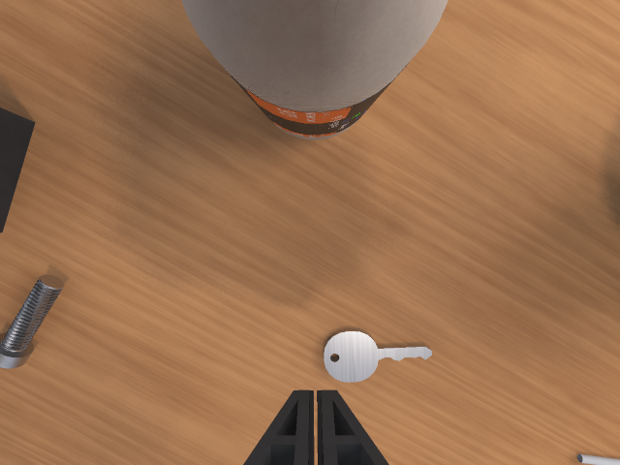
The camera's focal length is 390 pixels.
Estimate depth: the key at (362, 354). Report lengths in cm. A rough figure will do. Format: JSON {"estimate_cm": 17}
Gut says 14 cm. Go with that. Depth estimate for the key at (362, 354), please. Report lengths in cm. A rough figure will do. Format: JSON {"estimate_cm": 17}
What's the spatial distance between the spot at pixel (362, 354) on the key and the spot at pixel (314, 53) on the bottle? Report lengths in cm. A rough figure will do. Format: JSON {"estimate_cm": 14}
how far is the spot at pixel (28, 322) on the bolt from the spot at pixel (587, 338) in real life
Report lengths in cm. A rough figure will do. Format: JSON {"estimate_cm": 24}
